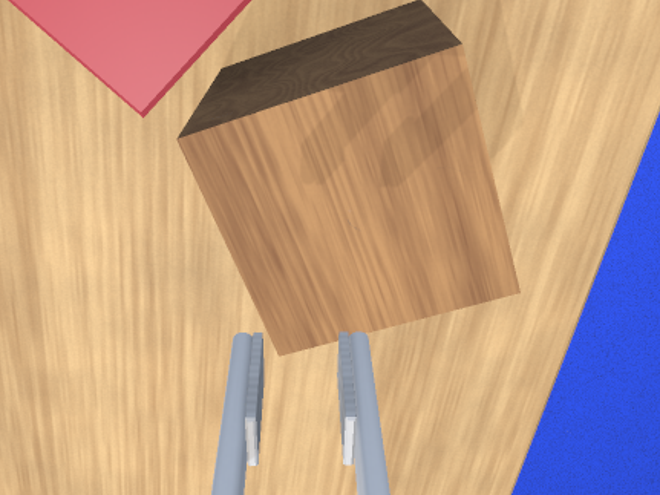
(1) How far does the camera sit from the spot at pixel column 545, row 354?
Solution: Approximately 22.8 centimetres.
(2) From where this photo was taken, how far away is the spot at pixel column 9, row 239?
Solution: Approximately 20.4 centimetres.
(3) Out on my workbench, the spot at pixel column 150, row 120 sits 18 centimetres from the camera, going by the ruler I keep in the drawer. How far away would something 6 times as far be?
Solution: 108 centimetres.
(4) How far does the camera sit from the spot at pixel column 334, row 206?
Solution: Approximately 12.9 centimetres.
